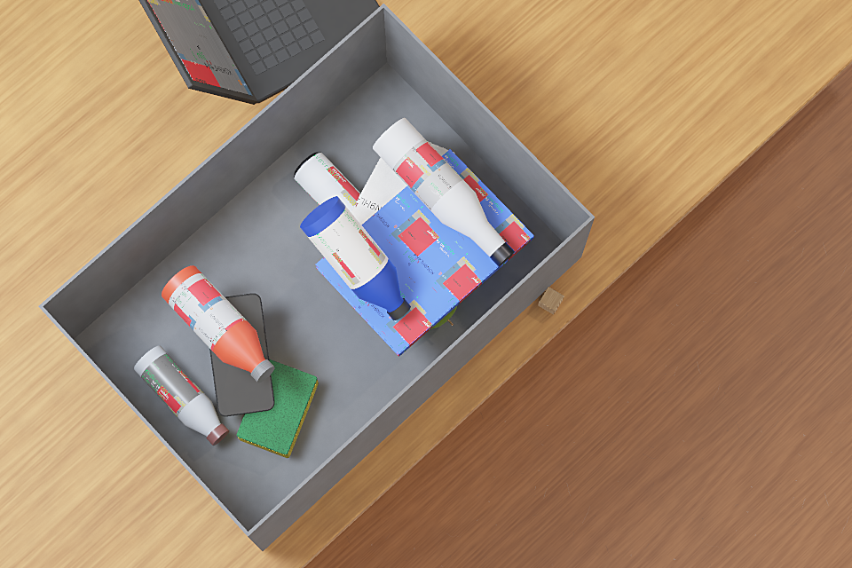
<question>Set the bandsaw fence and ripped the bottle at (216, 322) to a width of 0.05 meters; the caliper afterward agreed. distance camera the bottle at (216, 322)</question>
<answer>about 2.16 meters</answer>
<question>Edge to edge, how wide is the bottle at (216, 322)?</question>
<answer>0.05 meters</answer>
